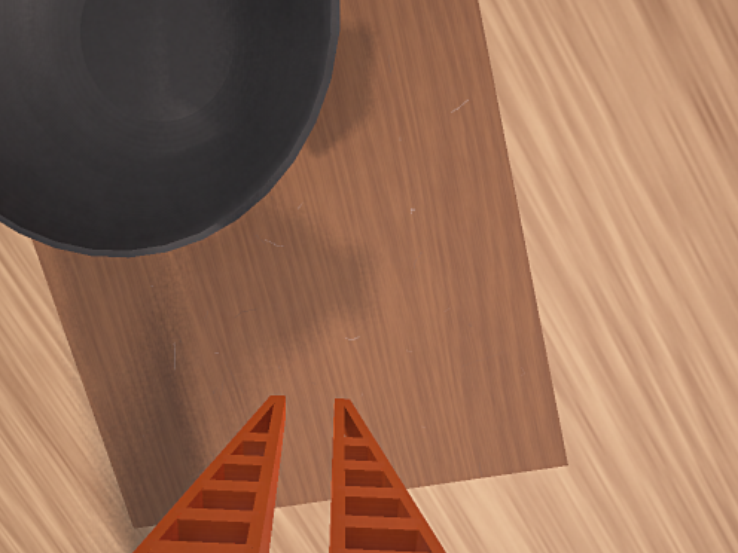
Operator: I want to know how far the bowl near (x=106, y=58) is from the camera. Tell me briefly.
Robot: That's 0.266 m.
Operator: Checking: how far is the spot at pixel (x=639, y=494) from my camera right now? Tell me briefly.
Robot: 0.306 m from the camera.
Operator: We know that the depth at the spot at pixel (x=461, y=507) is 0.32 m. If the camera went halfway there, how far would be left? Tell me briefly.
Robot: It works out to 0.16 m.
